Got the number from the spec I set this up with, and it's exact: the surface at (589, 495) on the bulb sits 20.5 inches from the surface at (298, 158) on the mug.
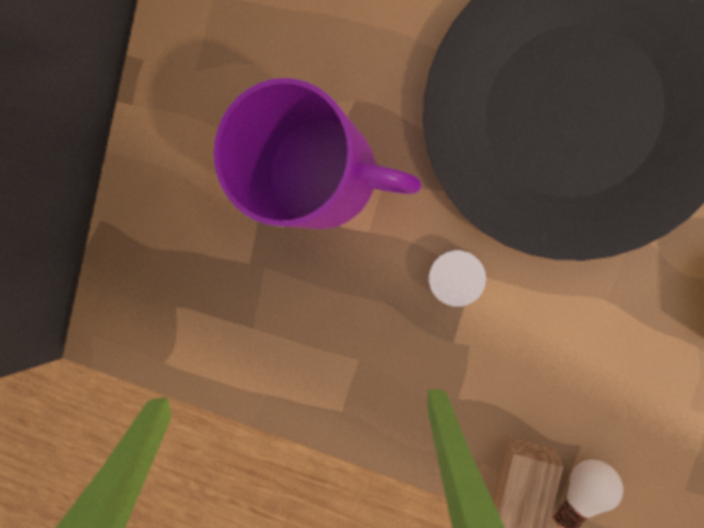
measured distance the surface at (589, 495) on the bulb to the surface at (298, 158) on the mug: 20.5 inches
